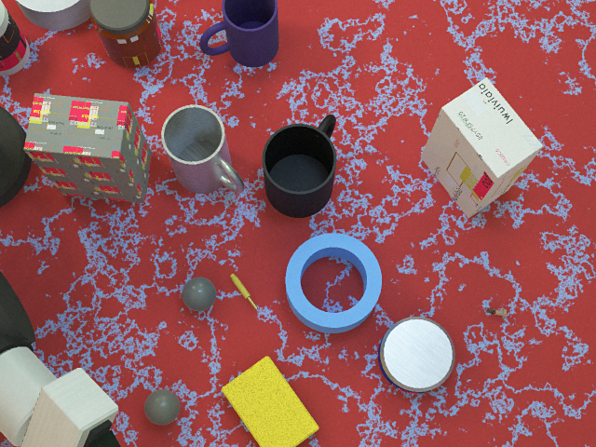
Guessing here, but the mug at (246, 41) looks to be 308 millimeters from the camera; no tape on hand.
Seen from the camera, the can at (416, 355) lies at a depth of 993 millimeters.
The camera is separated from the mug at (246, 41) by 1051 millimeters.
